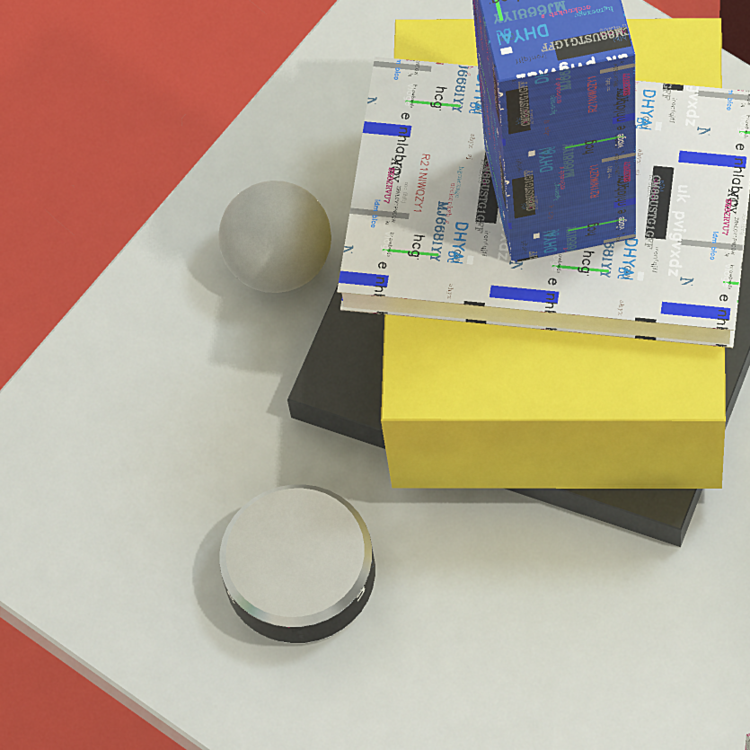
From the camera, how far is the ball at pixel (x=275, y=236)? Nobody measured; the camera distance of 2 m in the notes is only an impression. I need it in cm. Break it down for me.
Actual span ≈ 6.4 cm
Edge pixels: (218, 236), (330, 236)
Span in pixels = 330 - 218 = 112 px
Focal length ≈ 3530 px
Distance = focal length × actual span / span in pixels = 3530 × 6.4 / 112 = 201.7 cm
